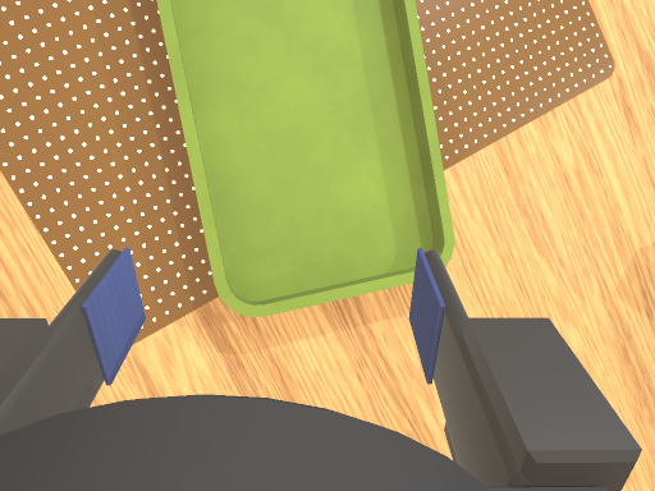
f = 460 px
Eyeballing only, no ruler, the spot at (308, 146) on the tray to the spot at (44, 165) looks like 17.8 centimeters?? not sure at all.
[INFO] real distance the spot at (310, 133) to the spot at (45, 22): 17.1 centimeters
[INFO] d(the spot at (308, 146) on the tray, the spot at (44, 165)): 16.2 centimeters
